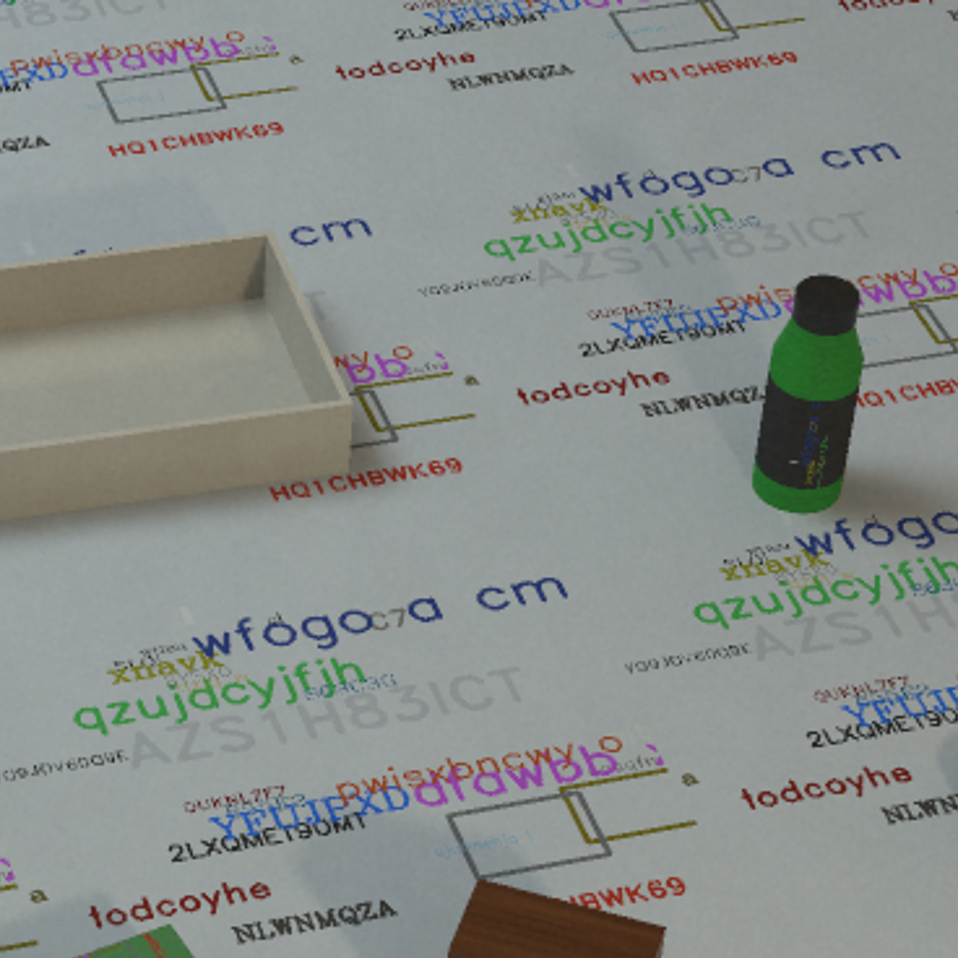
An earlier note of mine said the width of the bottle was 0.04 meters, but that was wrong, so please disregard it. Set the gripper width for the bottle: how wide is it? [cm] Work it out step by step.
Distance ~ 187.6 cm
Edges: (766, 386), (856, 401)
Size in the image = sqrt((856 - 766)**2 + (401 - 386)**2) = 91 px
Focal length ~ 4010 px
Real size = distance * size in the image / focal length = 187.6 * 91 / 4010 = 4.3 cm
